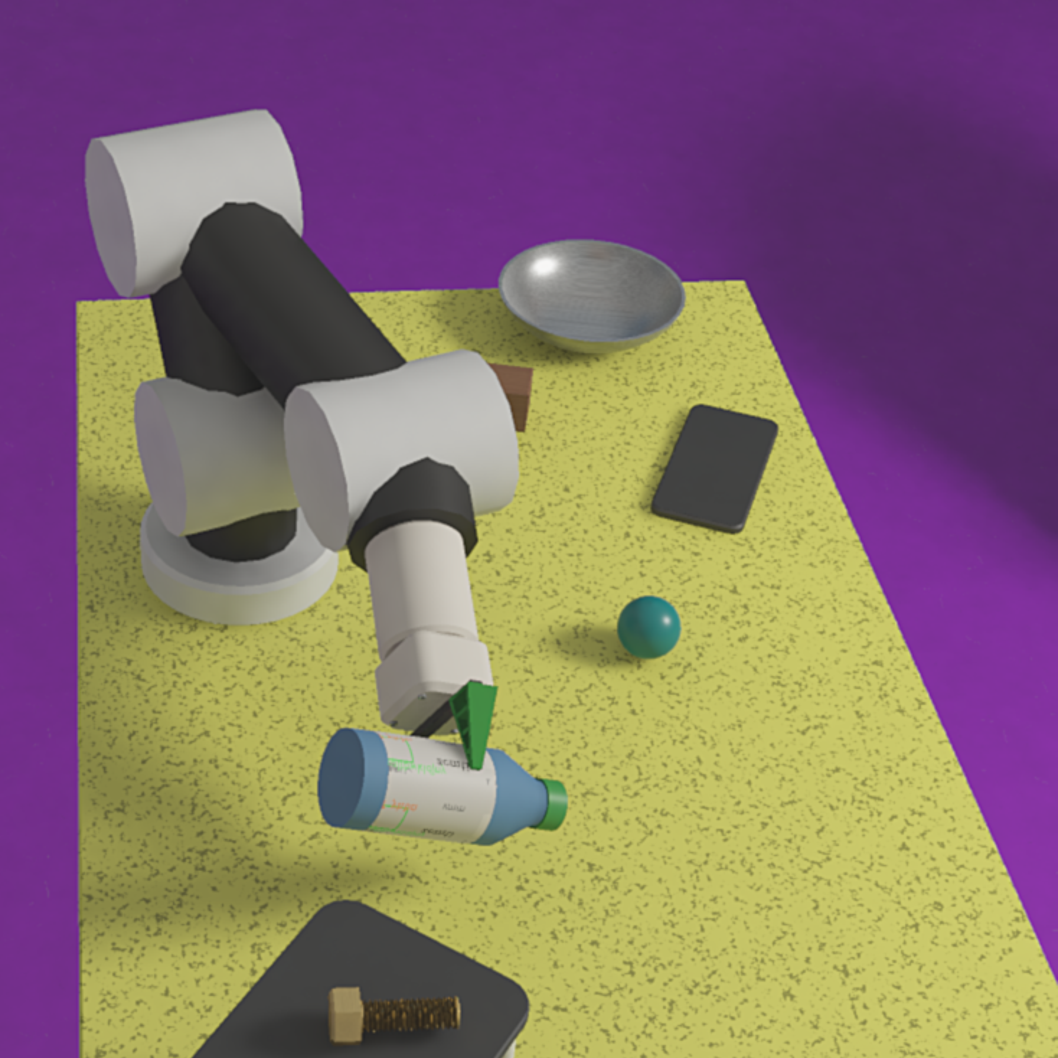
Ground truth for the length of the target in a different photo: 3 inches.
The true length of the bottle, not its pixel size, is 6 inches.
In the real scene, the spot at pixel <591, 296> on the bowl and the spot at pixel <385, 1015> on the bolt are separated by 35 inches, point to point.
